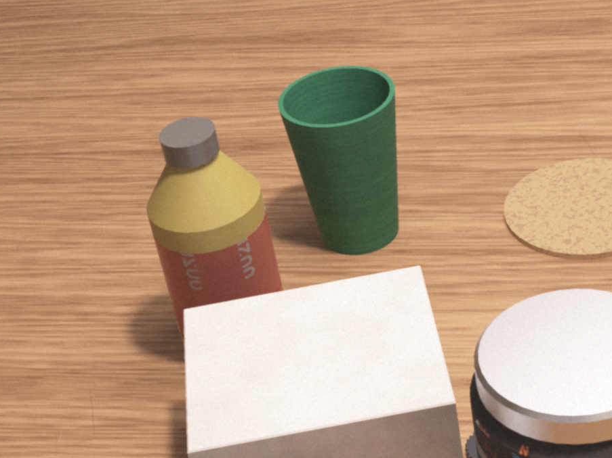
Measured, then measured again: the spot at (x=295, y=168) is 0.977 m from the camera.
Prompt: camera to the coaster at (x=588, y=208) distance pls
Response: 0.878 m

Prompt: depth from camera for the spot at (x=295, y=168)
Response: 0.977 m

